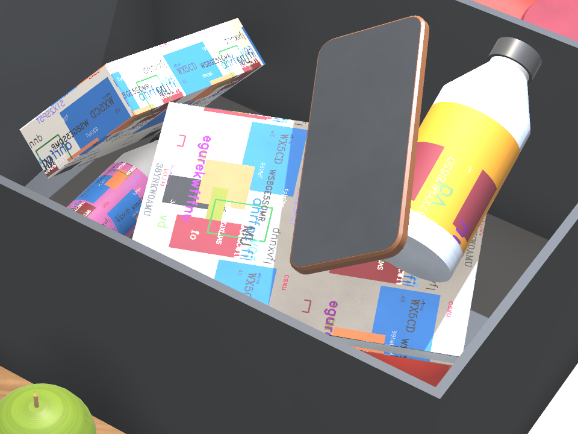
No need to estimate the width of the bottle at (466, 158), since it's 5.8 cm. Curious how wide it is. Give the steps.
Physical size = 5.8 cm, as given
No estimate is needed, so the answer is 5.8 cm.
